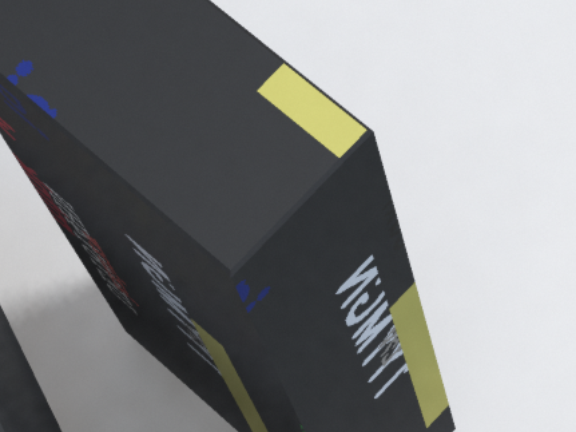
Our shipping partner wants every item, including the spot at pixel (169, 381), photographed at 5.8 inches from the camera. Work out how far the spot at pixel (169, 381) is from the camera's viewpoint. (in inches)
23
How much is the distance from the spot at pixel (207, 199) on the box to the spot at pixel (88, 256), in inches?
5
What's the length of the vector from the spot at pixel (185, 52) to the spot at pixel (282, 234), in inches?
1.6
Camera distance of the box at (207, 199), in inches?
16
